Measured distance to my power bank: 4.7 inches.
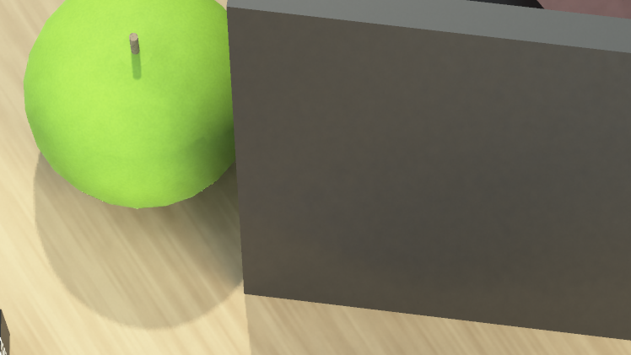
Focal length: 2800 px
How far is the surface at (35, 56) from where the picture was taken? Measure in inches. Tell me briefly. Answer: The depth of the surface at (35, 56) is 31.9 inches.
